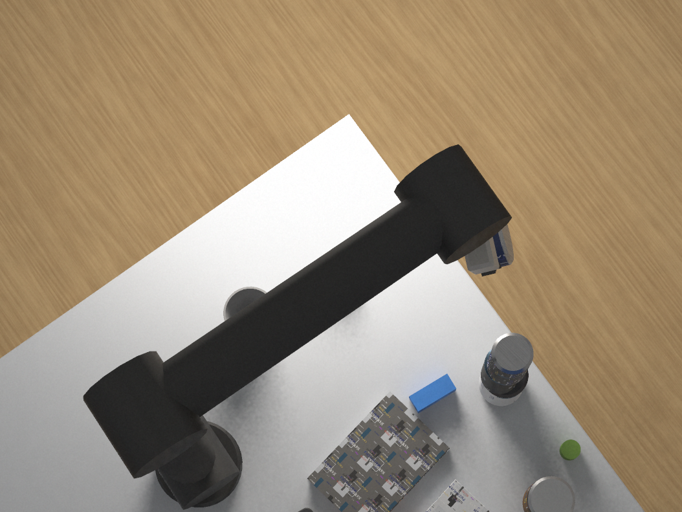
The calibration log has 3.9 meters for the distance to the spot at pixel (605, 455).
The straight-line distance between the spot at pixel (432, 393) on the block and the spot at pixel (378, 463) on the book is 0.16 meters.
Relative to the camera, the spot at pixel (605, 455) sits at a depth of 3.9 meters.
